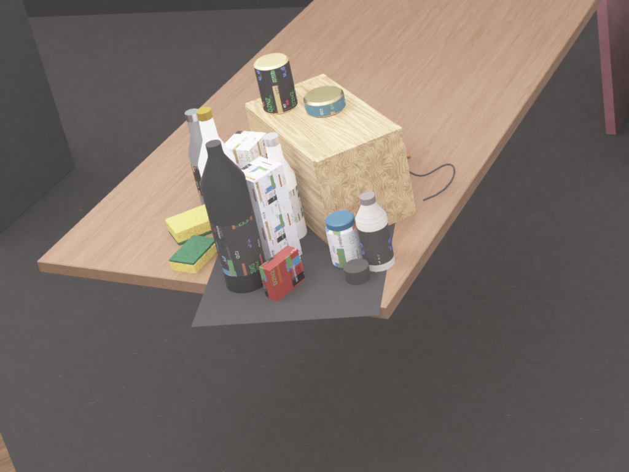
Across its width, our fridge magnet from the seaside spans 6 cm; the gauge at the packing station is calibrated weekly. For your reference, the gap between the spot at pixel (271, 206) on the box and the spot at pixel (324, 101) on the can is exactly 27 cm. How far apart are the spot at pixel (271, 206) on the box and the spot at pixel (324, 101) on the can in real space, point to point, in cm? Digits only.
27

